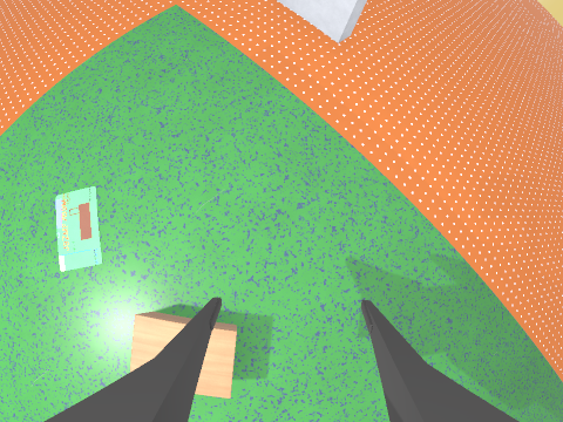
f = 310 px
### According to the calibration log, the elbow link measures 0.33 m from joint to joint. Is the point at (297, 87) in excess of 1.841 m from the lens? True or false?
false

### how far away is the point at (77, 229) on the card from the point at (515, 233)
1.554 m

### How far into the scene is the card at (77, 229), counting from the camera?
0.285 m

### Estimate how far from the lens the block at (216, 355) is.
0.222 m

